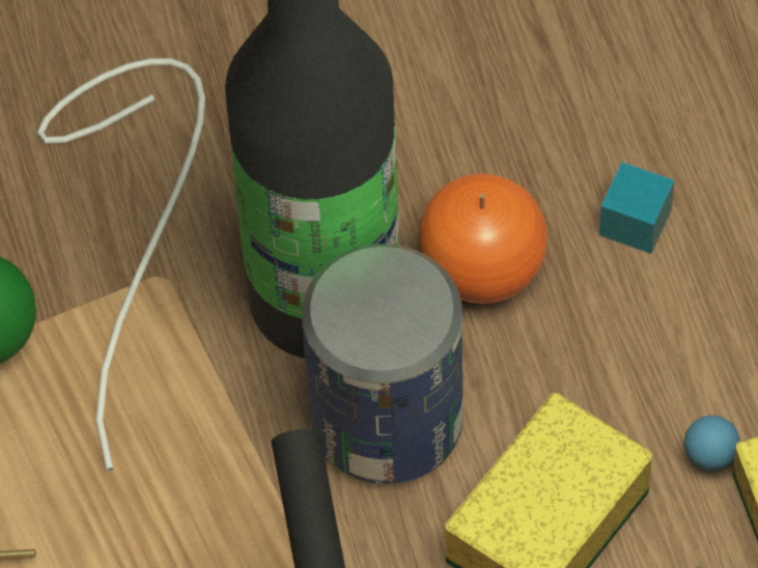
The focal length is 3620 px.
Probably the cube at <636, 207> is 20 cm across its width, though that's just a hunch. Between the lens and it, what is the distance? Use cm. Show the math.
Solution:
True size ≈ 3.2 cm
Edge pixels: (606, 197), (667, 218)
Size in the image = sqrt((667 - 606)^2 + (218 - 197)^2) = 65 px
Distance from the camera = focal length * true size / size in the image = 3620 * 3.2 / 65 = 178.2 cm
